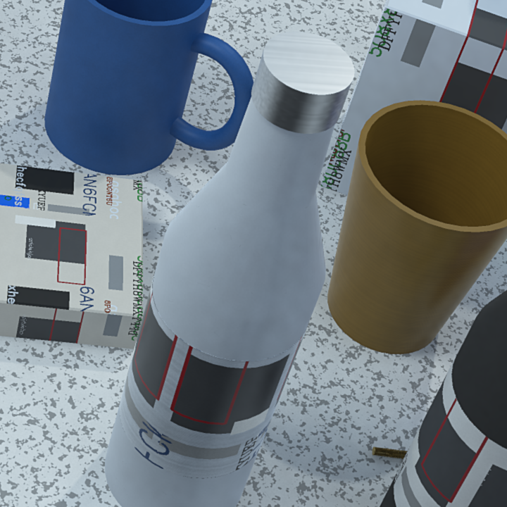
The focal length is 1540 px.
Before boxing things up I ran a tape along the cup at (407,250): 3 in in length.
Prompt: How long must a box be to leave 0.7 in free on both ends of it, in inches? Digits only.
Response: 4.4

